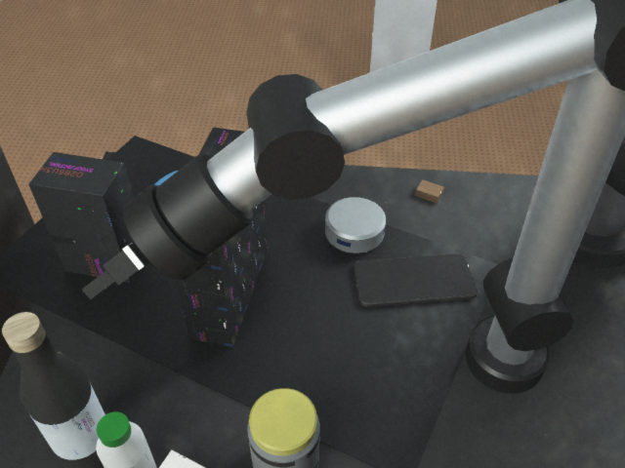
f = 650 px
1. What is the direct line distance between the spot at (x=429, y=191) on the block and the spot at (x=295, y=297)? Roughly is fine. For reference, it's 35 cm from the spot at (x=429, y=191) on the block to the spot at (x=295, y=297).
35 cm
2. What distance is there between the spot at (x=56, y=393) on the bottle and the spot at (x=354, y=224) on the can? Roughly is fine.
57 cm
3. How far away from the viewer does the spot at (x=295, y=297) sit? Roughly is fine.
109 cm
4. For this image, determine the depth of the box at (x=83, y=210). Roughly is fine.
99 cm
